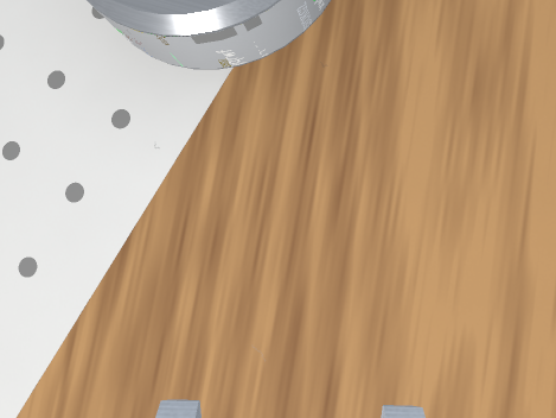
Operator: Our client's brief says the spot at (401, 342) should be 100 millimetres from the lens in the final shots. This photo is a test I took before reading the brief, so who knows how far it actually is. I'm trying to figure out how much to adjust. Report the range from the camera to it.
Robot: 181 millimetres
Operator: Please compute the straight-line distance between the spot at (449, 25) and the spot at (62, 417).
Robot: 164 millimetres
